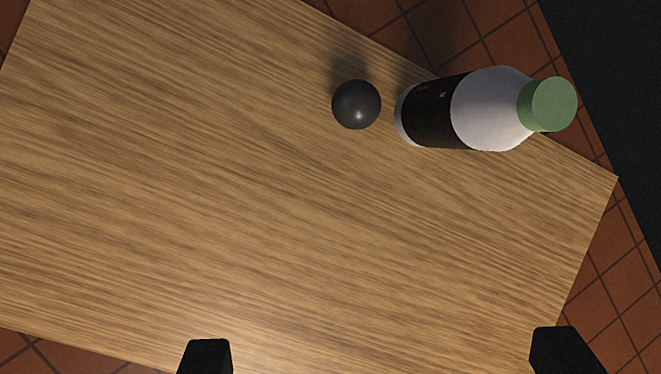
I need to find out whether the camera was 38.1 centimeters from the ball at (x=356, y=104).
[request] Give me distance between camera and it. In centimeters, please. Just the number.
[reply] 34.6
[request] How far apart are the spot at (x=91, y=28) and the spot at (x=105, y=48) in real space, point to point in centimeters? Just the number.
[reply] 1.6
